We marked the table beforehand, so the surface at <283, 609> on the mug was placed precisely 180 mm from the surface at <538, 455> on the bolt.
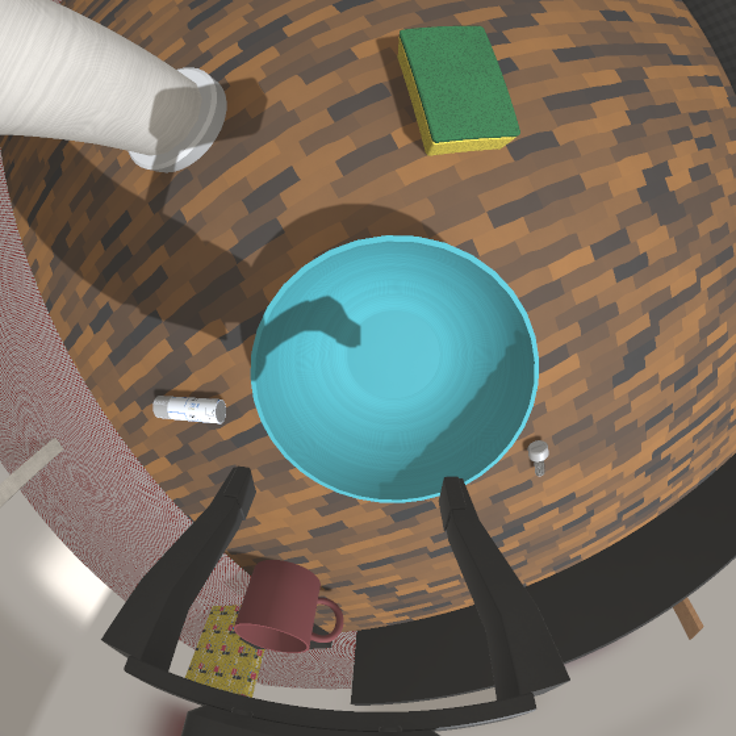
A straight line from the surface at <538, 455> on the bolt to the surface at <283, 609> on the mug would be 180 mm long.
